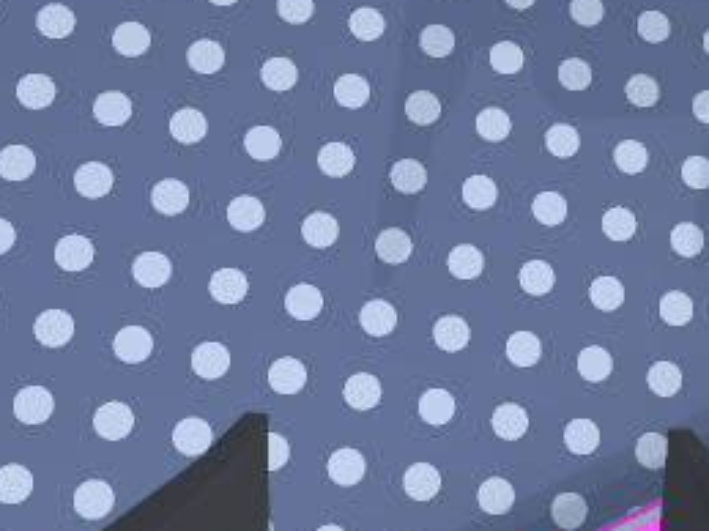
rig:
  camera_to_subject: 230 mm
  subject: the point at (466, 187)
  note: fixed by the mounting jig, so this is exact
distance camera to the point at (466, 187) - 230 mm
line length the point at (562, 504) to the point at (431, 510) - 29 mm
